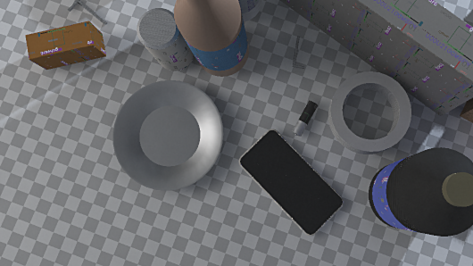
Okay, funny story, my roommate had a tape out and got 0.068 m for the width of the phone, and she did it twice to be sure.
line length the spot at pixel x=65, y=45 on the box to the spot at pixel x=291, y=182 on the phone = 0.35 m
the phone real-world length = 0.142 m
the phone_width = 0.068 m
